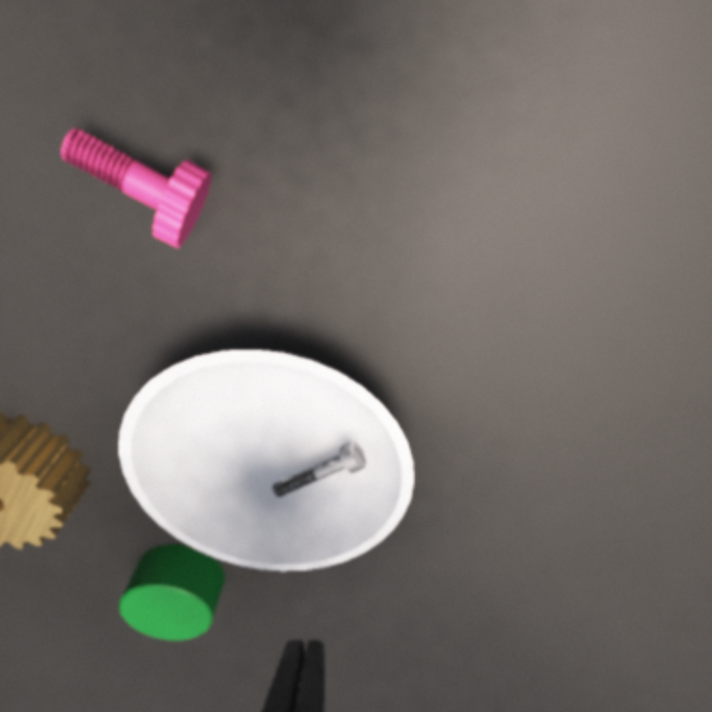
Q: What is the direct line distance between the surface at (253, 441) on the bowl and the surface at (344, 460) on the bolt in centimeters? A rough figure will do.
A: 3 cm
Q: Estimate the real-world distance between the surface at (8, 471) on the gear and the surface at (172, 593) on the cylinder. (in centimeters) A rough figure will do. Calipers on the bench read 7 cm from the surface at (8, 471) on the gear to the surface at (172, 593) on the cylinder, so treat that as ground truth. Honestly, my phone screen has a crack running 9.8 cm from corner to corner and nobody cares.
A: 7 cm
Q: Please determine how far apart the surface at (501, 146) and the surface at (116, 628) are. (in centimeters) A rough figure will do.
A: 26 cm
